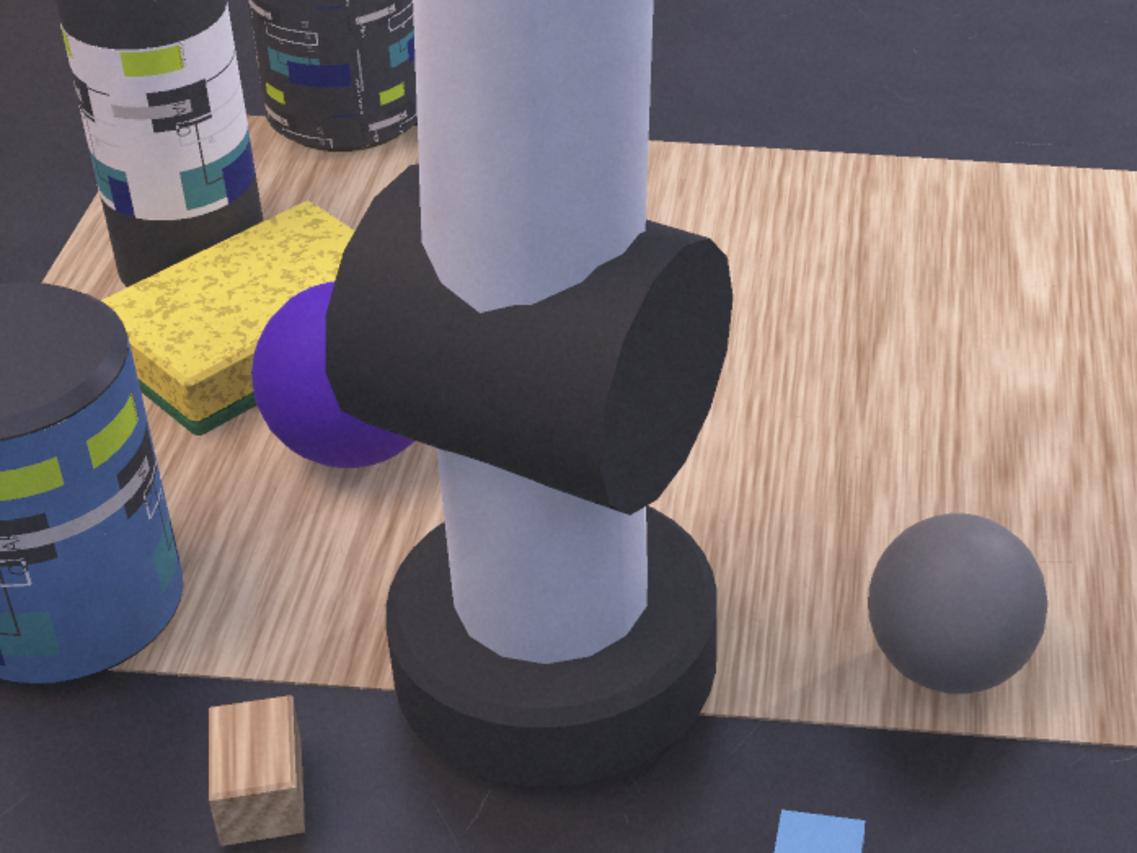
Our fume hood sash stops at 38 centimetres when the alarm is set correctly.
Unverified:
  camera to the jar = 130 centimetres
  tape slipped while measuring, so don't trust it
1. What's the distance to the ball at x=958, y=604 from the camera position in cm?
59.5
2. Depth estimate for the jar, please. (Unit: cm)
81.7
